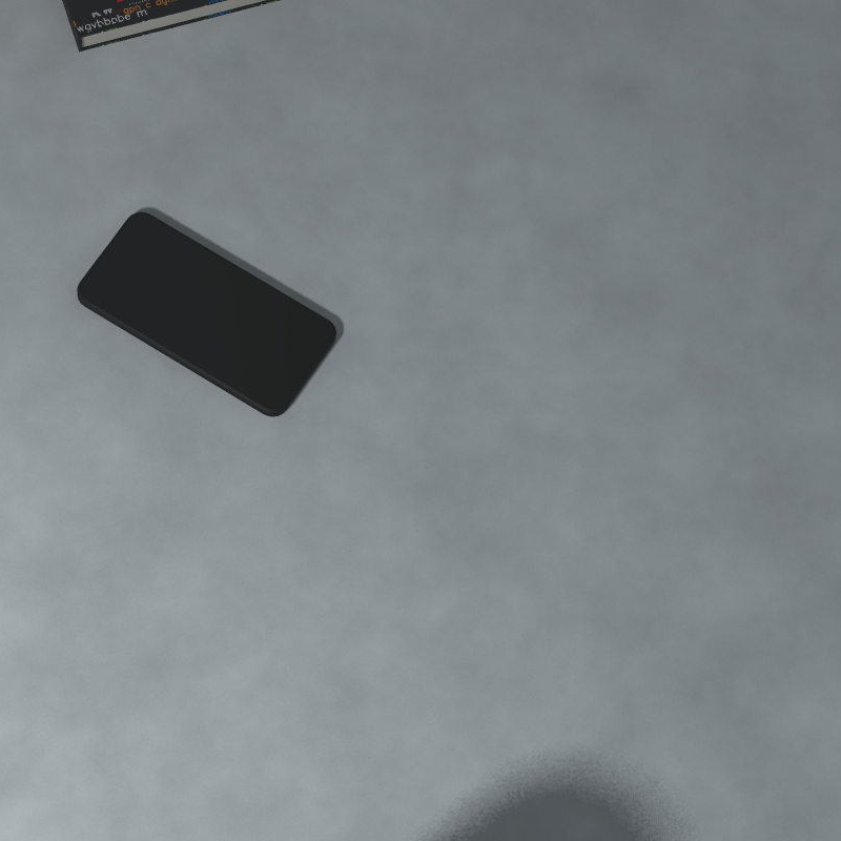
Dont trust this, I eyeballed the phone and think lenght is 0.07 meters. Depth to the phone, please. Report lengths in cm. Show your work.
True span ≈ 14.3 cm
Edges: (103, 251), (310, 375)
Span in the image = √((310 − 103)² + (375 − 251)²) = 241 px
Focal length ≈ 3390 px
Depth = focal length × true span ÷ span in the image = 3390 × 14.3 ÷ 241 = 201.1 cm
